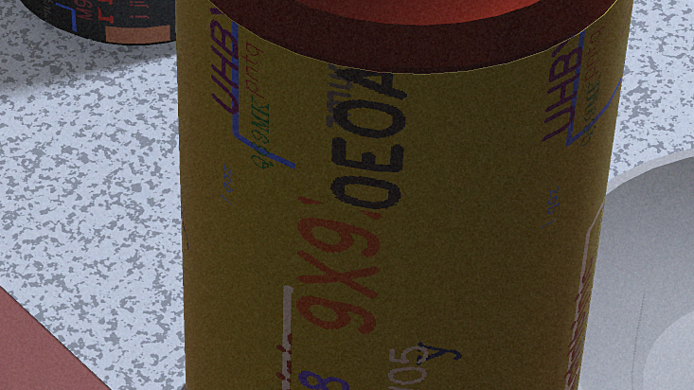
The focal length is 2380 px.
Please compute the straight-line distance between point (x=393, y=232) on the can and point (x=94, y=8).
15 inches

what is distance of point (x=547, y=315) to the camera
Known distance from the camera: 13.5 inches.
13.5 inches

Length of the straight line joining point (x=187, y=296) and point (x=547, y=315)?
2.2 inches

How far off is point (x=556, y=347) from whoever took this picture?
13.8 inches

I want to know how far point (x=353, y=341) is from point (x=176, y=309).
11 inches

